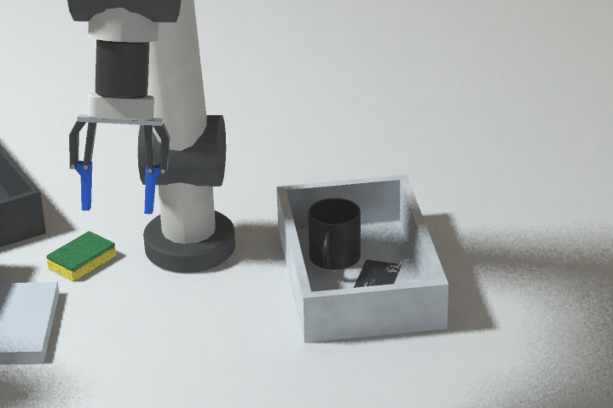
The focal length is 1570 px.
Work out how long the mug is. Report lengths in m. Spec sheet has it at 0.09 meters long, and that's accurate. 0.09 meters
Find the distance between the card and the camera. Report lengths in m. About 1.88 meters
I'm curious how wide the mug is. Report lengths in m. About 0.06 meters
